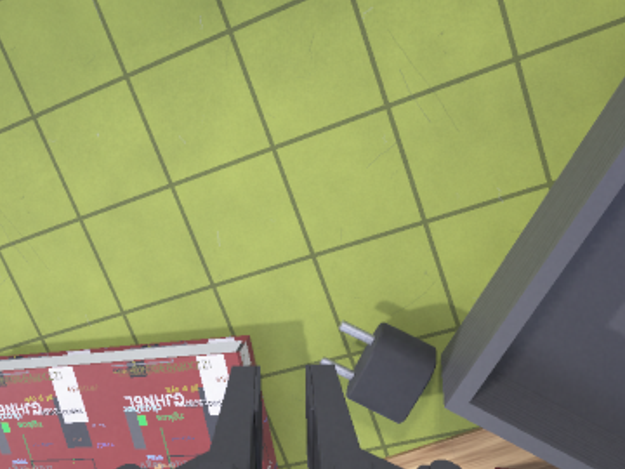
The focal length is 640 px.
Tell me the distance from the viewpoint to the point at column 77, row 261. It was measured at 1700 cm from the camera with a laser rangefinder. Roughly 29 cm. The 1700 cm figure must have the wrong number or unit.
